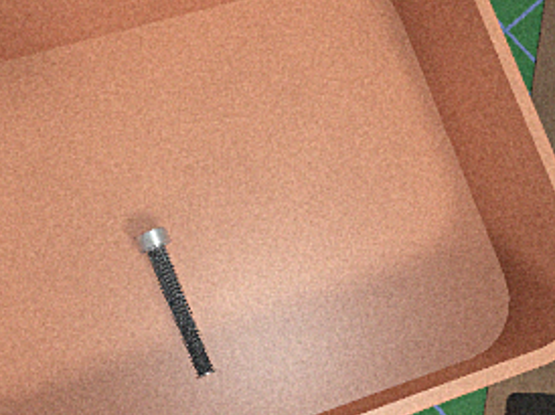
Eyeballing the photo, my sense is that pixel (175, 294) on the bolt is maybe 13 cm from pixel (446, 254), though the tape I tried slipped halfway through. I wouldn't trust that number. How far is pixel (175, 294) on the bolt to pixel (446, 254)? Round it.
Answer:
about 11 cm
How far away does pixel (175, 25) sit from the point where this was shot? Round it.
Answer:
about 33 cm
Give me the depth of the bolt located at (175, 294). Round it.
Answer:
about 30 cm
